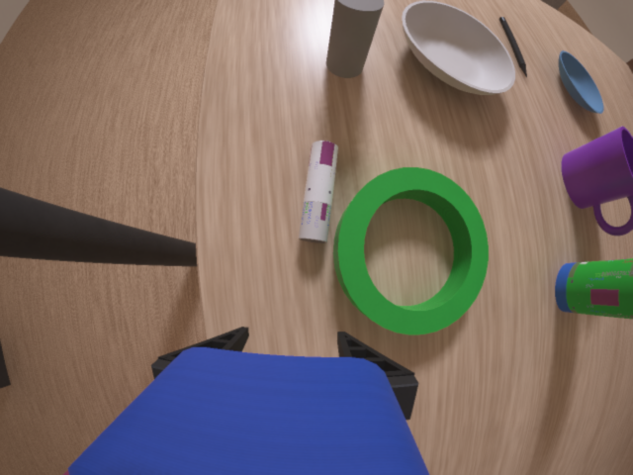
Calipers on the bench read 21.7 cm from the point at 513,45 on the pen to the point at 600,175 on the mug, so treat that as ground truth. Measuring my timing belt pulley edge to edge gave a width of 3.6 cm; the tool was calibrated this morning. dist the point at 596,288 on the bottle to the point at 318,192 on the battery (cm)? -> roughly 27.5 cm
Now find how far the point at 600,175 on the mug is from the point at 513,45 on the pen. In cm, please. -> 21.7 cm
